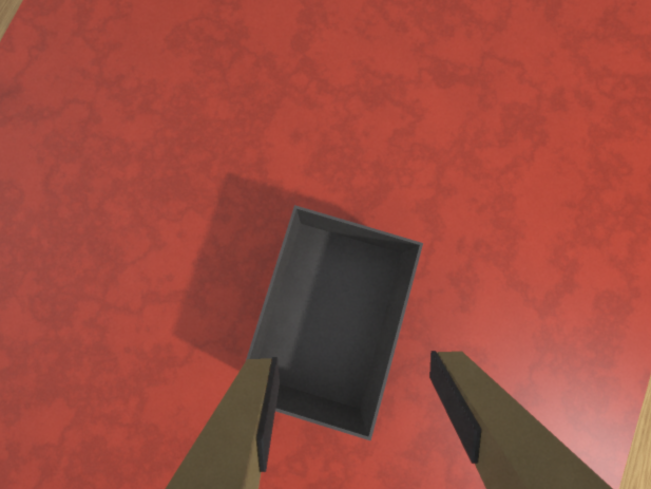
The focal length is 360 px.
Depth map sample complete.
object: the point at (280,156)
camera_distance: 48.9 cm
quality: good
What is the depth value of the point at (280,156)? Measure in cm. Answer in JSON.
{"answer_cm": 48.9}
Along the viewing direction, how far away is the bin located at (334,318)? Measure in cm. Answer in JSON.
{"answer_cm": 46}
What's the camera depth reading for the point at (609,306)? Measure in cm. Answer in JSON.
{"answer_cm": 47.1}
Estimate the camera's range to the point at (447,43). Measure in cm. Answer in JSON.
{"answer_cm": 51.4}
